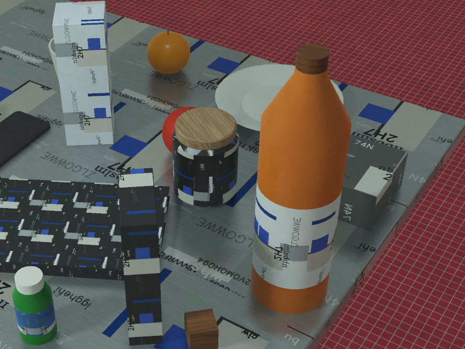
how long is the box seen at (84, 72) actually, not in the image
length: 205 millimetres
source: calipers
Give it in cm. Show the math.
True size ~ 20.5 cm (given)
No estimate is needed, so the answer is 20.5 cm.
